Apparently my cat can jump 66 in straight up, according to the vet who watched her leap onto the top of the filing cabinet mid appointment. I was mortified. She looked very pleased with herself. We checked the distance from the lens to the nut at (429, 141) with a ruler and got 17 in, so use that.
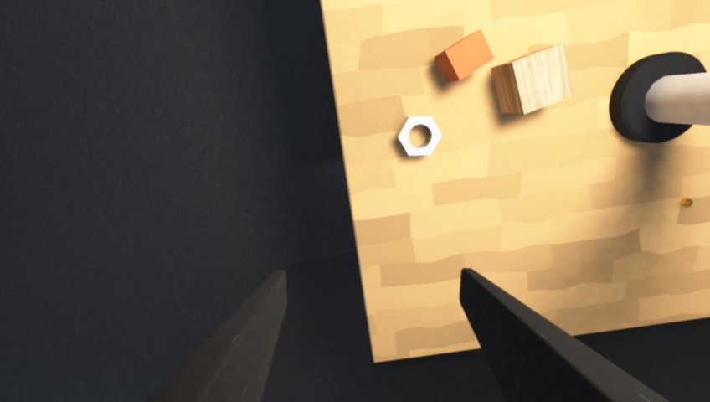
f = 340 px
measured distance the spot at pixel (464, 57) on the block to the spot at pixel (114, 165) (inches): 58
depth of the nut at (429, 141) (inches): 17
